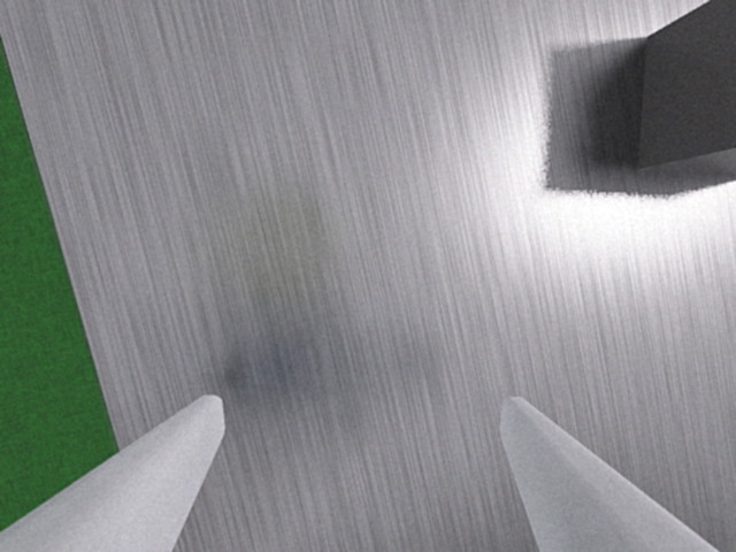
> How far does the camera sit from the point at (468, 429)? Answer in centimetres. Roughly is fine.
15 centimeters
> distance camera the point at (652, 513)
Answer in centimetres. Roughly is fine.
7 centimeters
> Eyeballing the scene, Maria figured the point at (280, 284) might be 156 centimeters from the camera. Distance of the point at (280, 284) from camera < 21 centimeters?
yes
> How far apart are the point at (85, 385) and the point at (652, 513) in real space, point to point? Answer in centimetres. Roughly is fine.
102 centimeters
